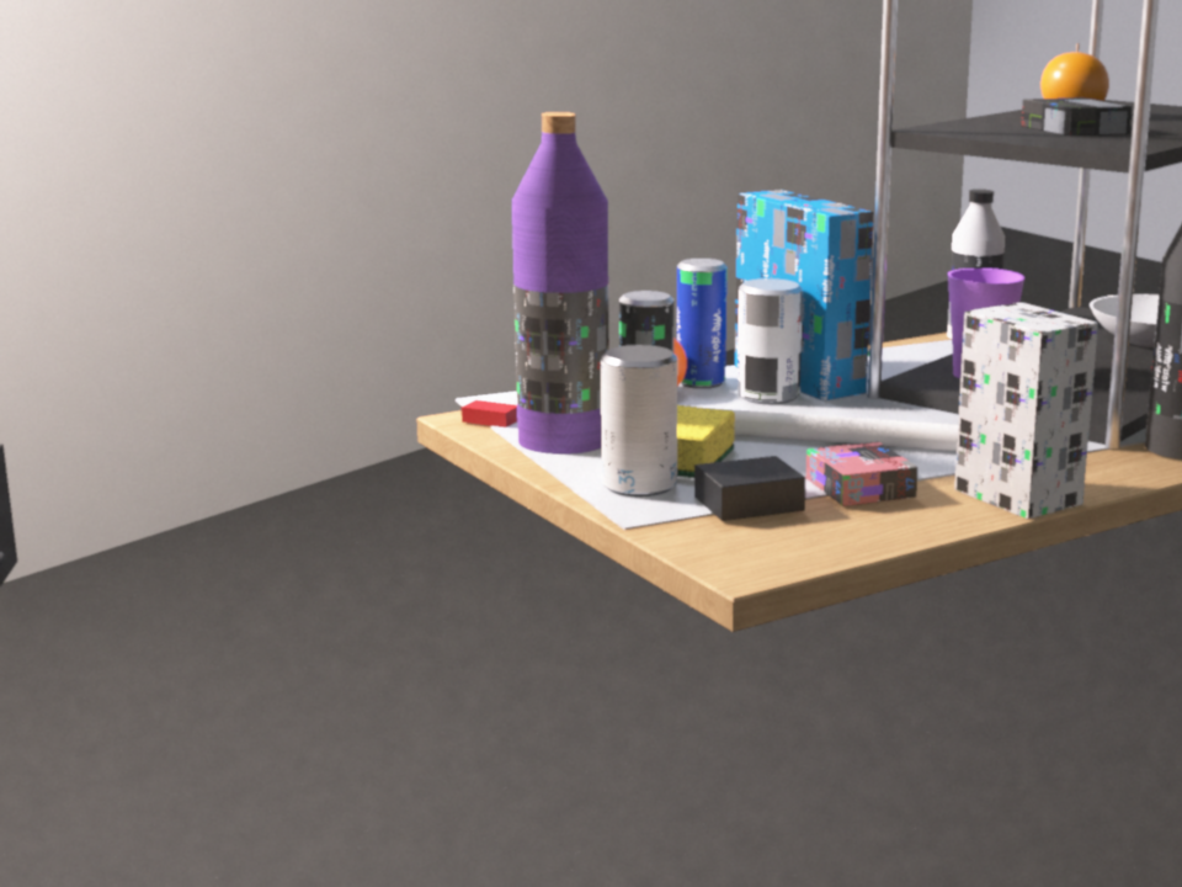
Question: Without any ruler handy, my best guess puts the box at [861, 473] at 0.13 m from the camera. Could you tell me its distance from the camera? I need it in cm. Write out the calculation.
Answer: True size ≈ 10.0 cm
Edge pixels: (808, 479), (917, 467)
Apparent size = √((917 - 808)² + (479 - 467)²) = 110 px
Focal length ≈ 1650 px
Depth = focal length · true size / apparent size = 1650 · 10.0 / 110 = 150.0 cm
